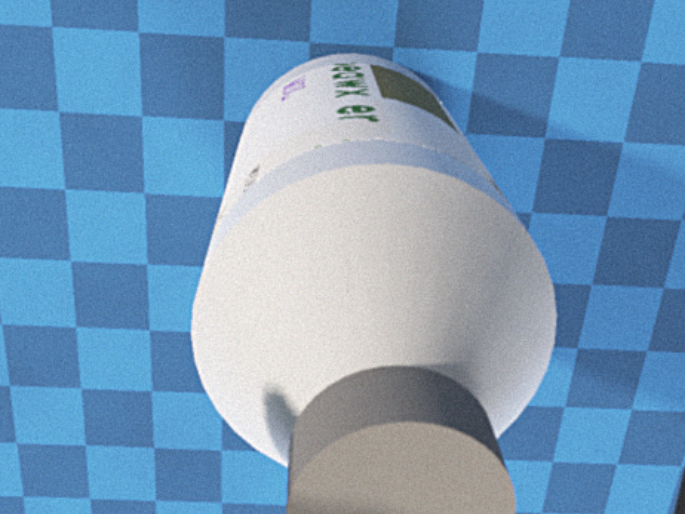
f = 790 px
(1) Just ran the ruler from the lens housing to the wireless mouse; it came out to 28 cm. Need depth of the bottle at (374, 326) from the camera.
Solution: I'd say 11.5 cm.
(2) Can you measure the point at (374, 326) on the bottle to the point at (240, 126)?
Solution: I get 13.4 cm.
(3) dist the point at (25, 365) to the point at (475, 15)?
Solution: It's about 18.4 cm.
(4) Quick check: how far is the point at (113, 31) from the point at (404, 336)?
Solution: Straight line: 15 cm.
